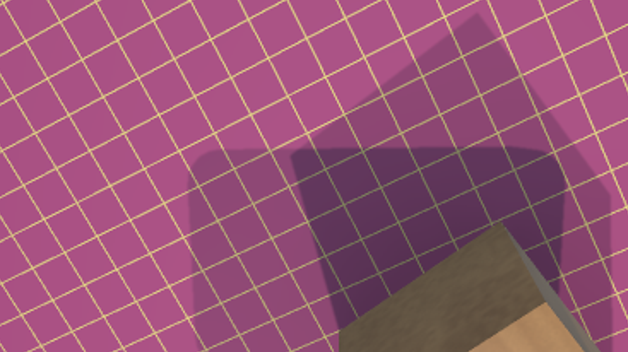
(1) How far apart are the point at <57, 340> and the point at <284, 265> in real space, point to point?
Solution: ~0.061 m
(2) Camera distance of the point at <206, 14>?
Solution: ~0.185 m
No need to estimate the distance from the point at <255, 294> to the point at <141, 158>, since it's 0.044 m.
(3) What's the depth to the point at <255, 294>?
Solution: ~0.209 m
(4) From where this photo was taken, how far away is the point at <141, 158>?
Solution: ~0.201 m
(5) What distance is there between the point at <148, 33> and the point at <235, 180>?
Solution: ~0.04 m
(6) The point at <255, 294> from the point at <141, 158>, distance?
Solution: 0.044 m
